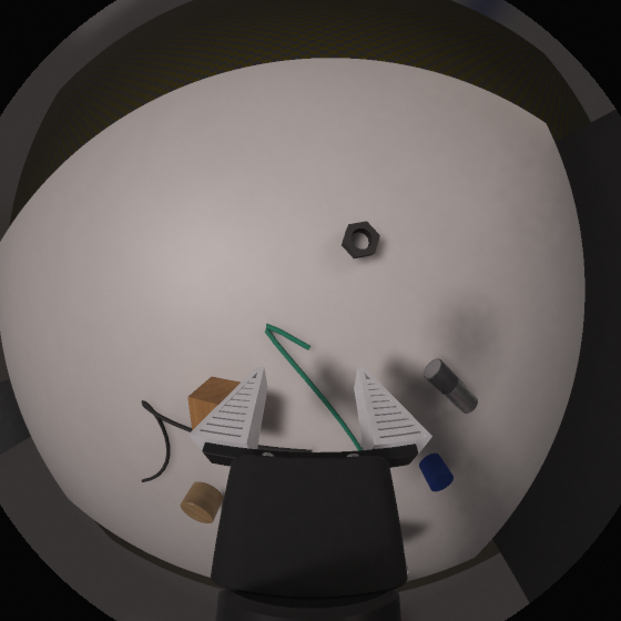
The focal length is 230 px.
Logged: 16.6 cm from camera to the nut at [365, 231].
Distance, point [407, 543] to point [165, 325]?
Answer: It comes to 49.8 cm.
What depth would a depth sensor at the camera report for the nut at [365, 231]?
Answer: 16.6 cm from the camera.
